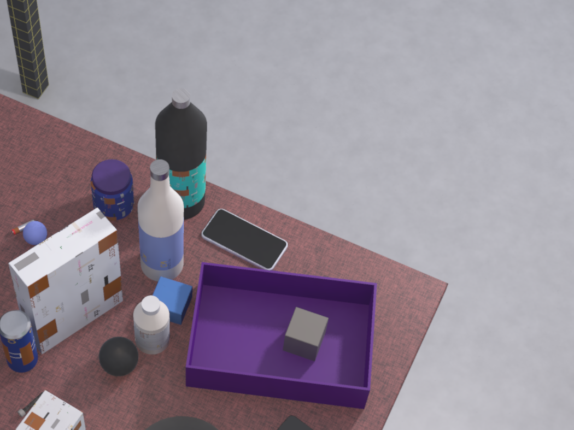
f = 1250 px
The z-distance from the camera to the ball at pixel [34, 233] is 7.2 feet.
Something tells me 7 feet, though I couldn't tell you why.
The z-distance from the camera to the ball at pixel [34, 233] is 7.2 feet.
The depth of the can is 6.6 feet.
